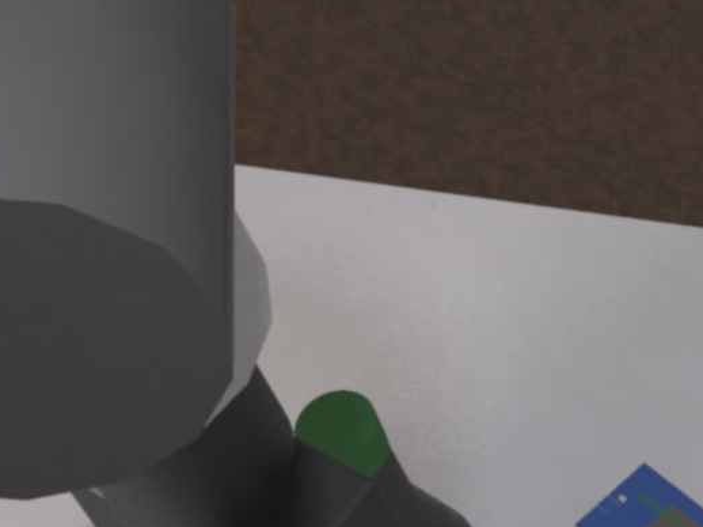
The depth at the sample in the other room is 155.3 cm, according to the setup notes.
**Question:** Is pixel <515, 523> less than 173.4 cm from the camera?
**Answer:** Yep.

